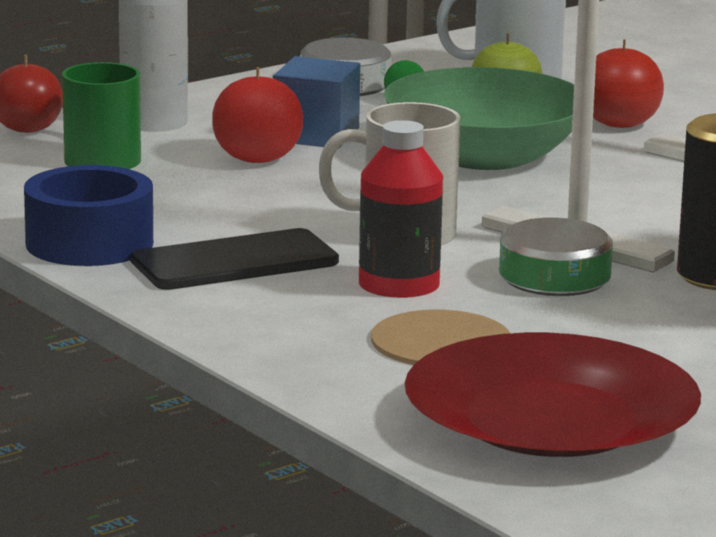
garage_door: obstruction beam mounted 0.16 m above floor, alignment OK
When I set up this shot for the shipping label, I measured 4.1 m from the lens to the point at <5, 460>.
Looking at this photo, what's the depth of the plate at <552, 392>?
2.25 m
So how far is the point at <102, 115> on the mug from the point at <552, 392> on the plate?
0.74 m
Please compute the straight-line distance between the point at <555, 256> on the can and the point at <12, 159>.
0.69 m
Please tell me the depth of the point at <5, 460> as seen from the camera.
4.1 m
